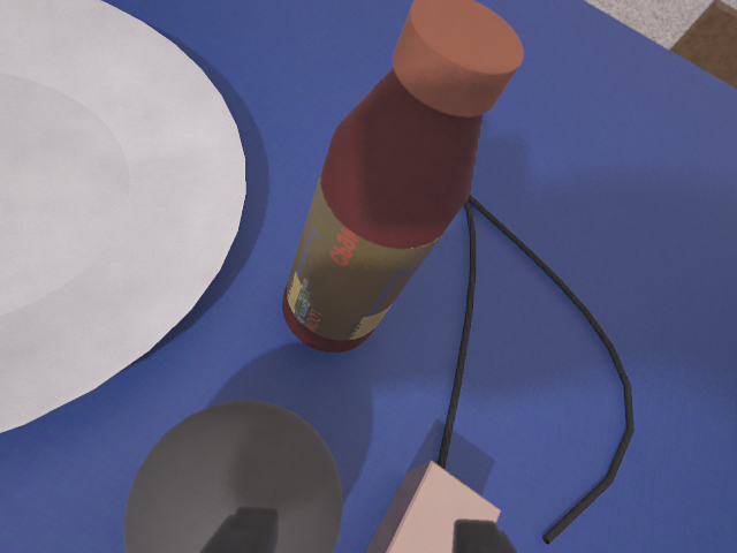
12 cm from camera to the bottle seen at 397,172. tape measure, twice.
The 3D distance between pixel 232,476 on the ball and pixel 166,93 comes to 18.2 cm.
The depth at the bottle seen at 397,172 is 12 cm.
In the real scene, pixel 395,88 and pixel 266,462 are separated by 9.4 cm, point to point.
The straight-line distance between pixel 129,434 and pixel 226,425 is 6.1 cm.
